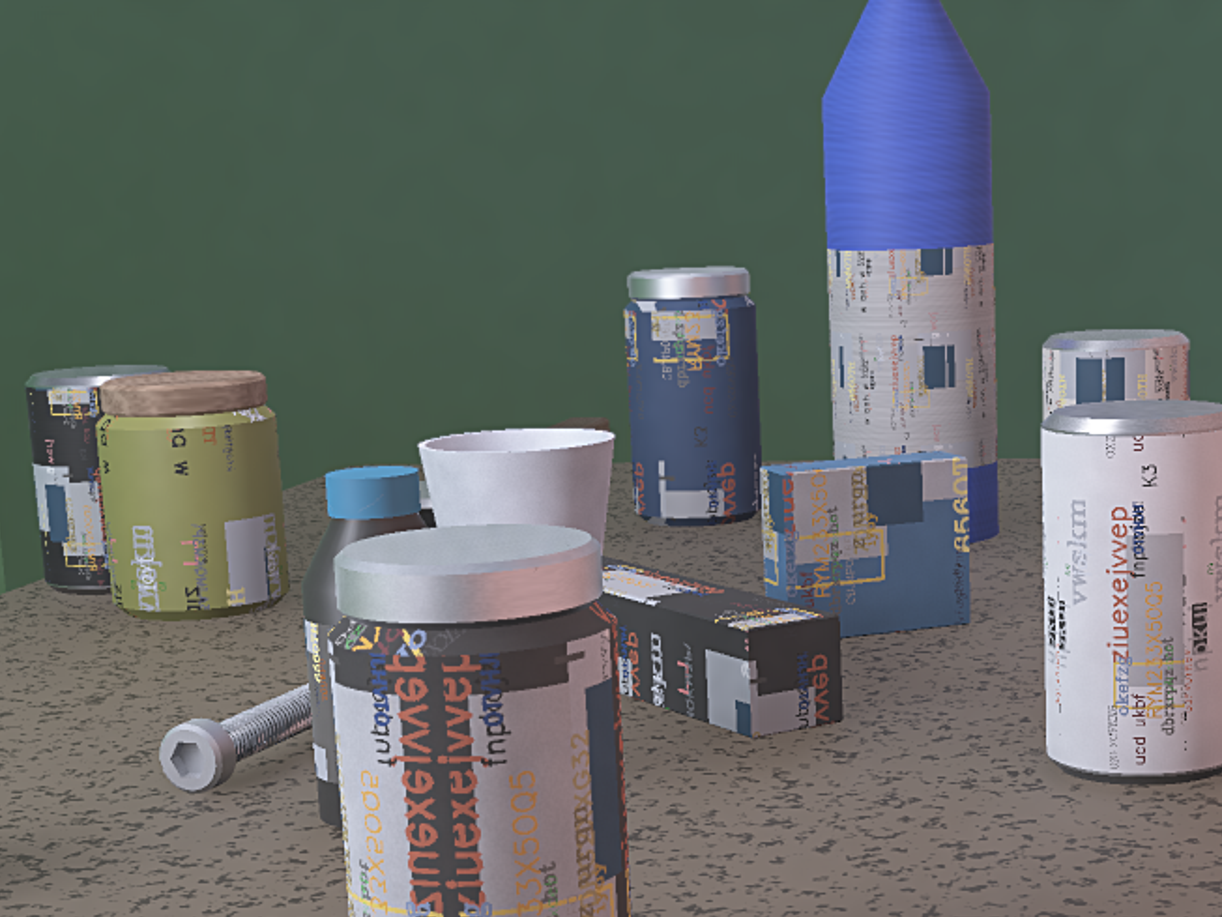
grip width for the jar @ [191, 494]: 8.2 centimetres
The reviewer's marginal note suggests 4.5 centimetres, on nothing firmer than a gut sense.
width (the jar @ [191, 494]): 8.2 centimetres
